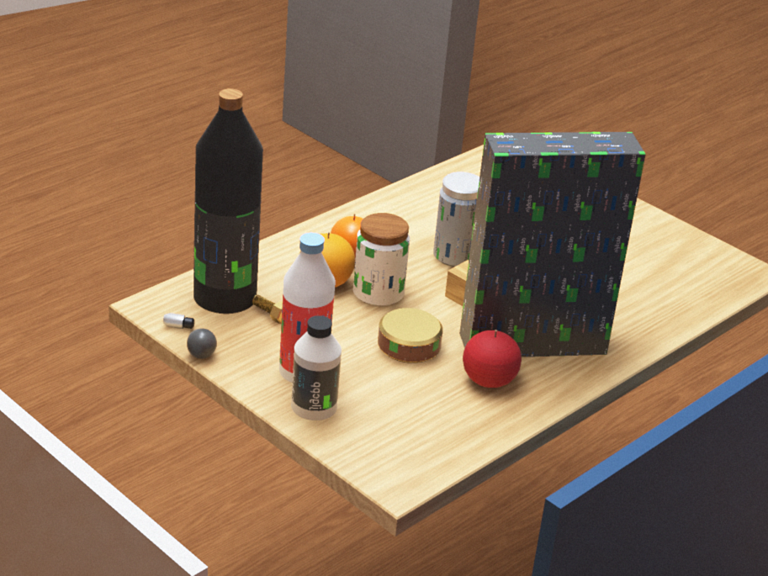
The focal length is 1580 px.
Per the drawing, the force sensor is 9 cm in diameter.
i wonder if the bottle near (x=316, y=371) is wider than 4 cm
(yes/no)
Yes.

